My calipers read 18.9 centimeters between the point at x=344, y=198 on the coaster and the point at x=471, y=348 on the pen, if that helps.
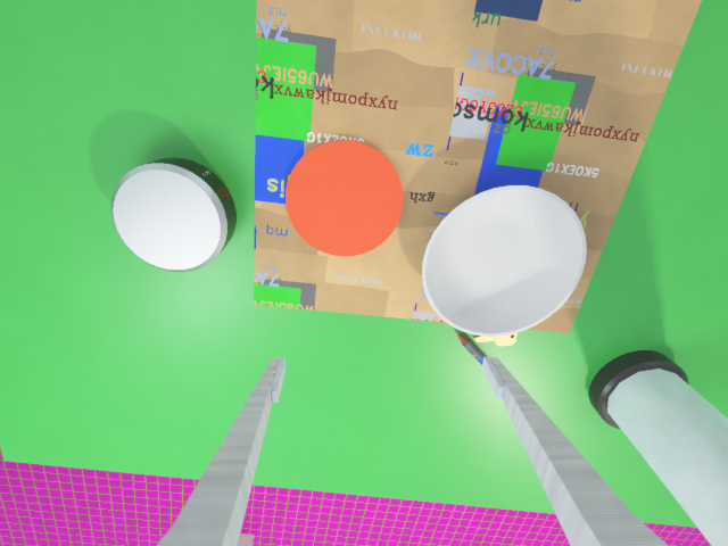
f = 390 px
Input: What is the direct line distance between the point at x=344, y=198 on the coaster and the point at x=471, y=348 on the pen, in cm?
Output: 18.9 centimeters
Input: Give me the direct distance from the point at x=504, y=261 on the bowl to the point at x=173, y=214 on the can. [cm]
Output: I get 27.2 centimeters.
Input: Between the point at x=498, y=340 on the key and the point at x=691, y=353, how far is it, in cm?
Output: It comes to 20.3 centimeters.
